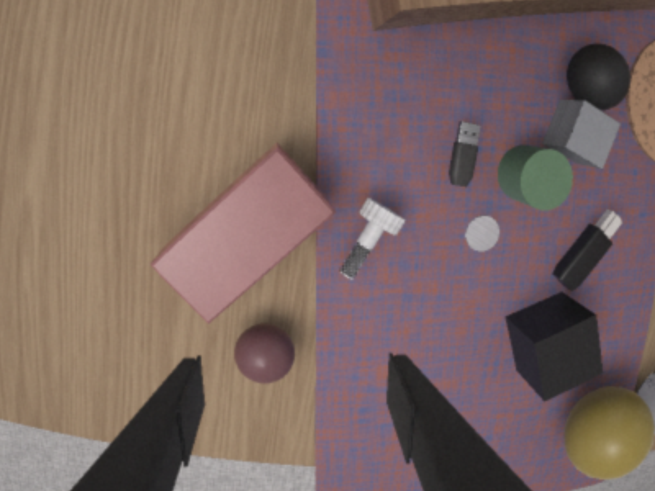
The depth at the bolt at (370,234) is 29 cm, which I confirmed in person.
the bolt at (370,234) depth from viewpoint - 29 cm.
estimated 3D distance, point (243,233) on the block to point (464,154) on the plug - 13.1 cm.
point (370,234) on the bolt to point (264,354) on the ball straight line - 8.7 cm.
